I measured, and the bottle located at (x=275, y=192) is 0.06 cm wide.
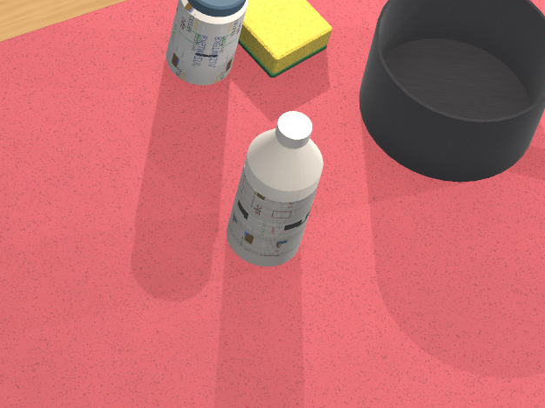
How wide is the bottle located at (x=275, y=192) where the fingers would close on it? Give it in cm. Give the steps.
0.06 cm can't be right, so I'll go by the picture.
Depth ≈ 314.4 cm
Endpoints: (240, 178), (313, 198)
Size in pixels = √((313 - 240)² + (198 - 178)²) = 76 px
Focal length ≈ 3640 px
Actual size = depth × size in pixels / focal length = 314.4 × 76 / 3640 = 6.6 cm
